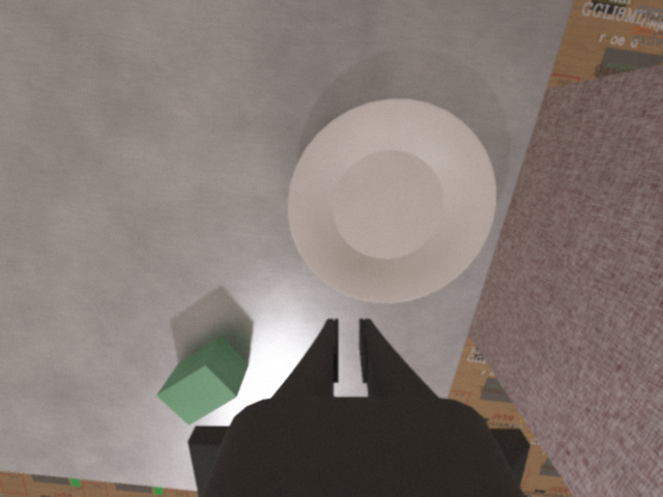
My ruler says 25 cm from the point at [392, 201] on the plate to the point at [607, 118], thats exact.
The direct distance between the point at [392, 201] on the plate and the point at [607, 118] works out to 25 cm.
